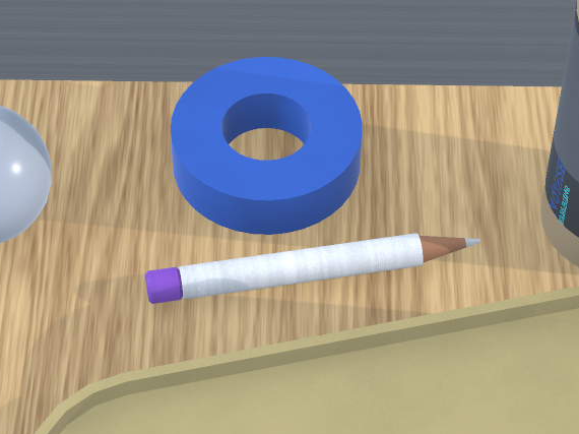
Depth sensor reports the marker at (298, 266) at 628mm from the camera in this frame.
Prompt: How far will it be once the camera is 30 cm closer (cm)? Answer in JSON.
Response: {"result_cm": 32.8}

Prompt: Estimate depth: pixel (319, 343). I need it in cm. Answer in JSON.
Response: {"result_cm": 60.8}

